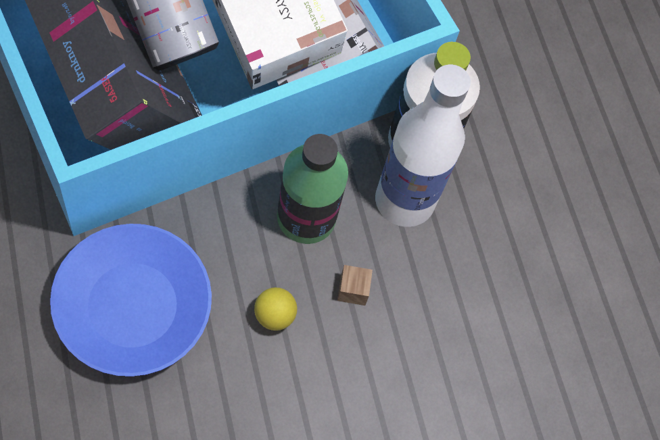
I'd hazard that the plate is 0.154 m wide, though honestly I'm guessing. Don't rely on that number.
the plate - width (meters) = 0.148
